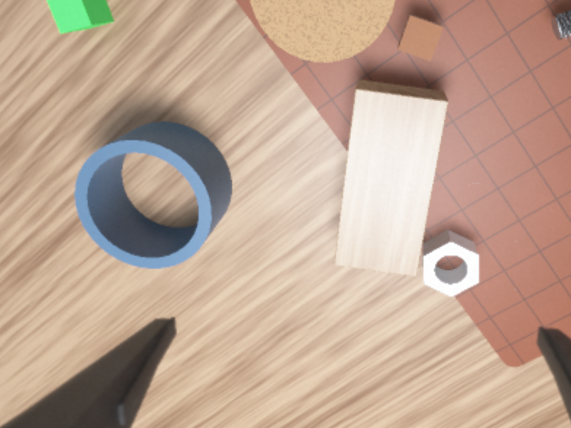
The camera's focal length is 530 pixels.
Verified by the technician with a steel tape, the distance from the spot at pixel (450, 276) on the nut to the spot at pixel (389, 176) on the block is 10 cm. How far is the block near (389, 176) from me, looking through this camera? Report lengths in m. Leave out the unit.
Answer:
0.331
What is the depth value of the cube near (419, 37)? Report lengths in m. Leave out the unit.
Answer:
0.302
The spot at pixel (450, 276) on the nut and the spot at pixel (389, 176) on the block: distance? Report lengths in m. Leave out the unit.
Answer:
0.1
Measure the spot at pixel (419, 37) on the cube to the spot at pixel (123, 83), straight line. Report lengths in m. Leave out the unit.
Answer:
0.205
